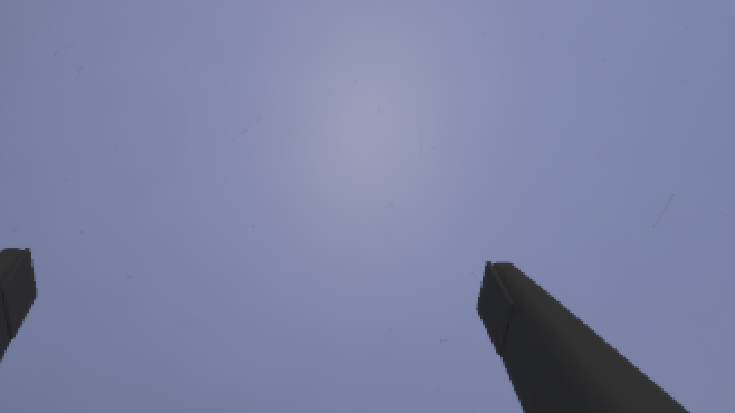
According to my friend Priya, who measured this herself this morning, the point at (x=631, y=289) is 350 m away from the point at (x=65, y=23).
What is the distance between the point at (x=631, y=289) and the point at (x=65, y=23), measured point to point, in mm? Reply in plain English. That 350 m doesn't fit this picture. I'd estimate 347 mm.
